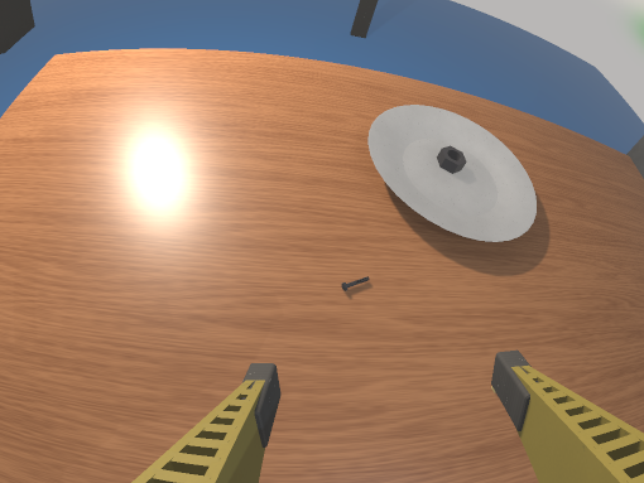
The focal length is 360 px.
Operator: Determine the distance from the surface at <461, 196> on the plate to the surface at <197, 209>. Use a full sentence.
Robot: In the real scene, the surface at <461, 196> on the plate and the surface at <197, 209> are separated by 303 mm, point to point.
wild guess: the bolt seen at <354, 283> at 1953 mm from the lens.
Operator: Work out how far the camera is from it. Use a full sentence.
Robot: Along the camera's viewing axis, the bolt seen at <354, 283> is 323 mm out.
